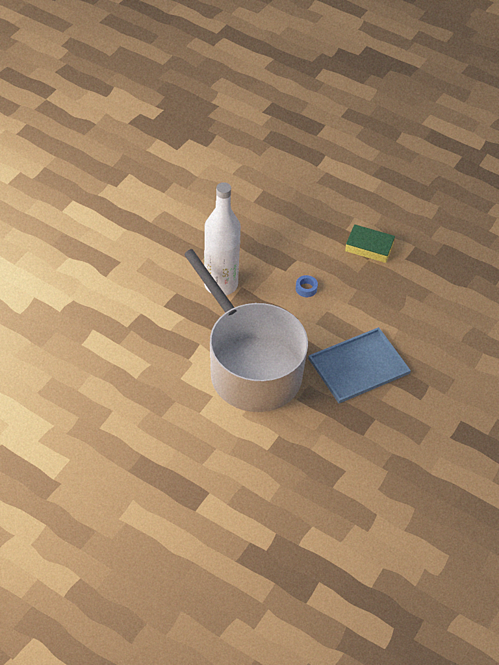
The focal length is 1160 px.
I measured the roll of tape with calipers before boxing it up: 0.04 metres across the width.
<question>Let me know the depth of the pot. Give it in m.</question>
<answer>2.09</answer>
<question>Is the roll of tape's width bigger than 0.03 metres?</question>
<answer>yes</answer>
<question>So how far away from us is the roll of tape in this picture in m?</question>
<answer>2.19</answer>
